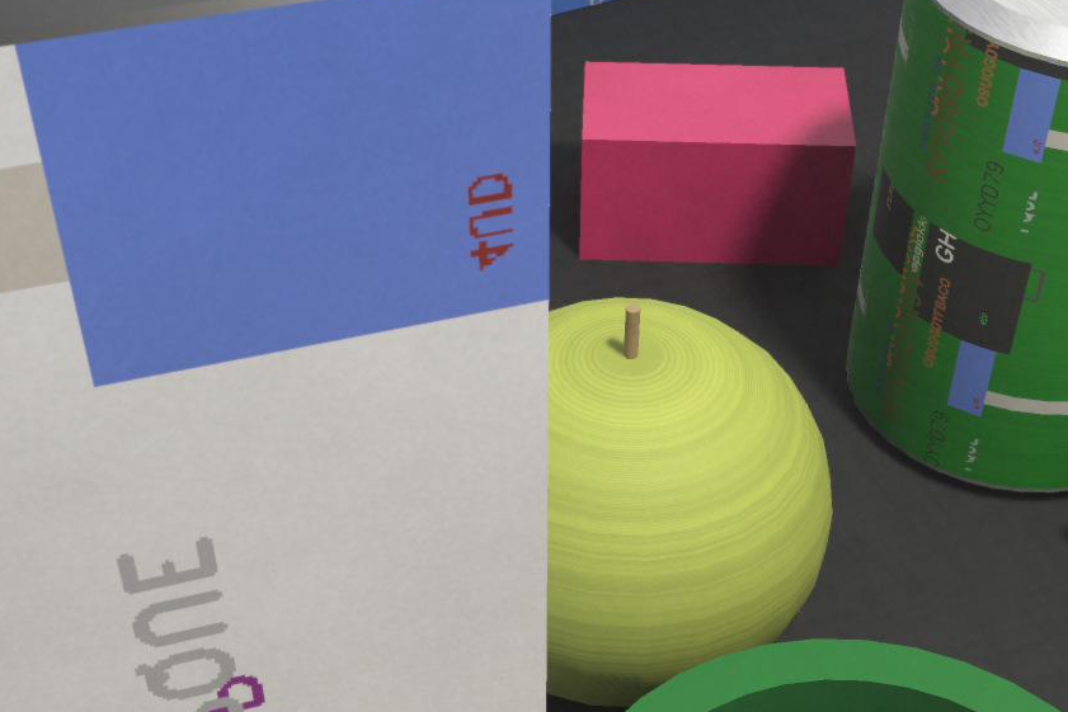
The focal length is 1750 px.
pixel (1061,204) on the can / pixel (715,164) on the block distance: 11.2 cm
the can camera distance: 32.6 cm
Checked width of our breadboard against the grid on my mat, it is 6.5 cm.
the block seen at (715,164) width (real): 6.5 cm
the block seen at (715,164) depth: 42 cm
